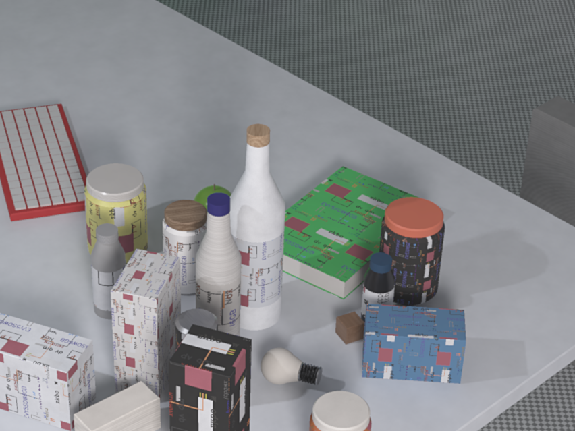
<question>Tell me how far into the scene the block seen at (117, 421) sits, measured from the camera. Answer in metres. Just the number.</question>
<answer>1.8</answer>
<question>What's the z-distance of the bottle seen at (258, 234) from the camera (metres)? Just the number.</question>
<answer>1.93</answer>
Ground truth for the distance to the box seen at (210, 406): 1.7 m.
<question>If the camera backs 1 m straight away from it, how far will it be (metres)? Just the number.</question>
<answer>2.7</answer>
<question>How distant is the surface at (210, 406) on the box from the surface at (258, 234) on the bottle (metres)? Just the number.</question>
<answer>0.32</answer>
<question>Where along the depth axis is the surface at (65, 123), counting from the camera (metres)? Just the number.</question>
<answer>2.43</answer>
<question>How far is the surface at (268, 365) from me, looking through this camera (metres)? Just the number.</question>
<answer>1.92</answer>
